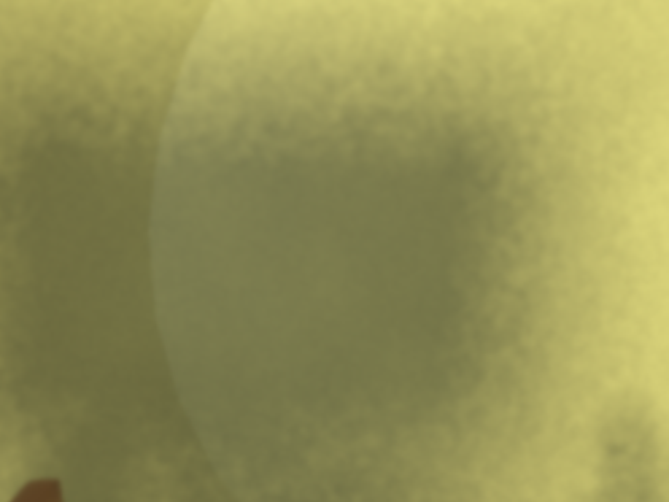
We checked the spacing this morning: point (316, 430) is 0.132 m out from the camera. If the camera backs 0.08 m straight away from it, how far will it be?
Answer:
0.212 m
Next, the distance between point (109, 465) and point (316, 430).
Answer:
0.022 m
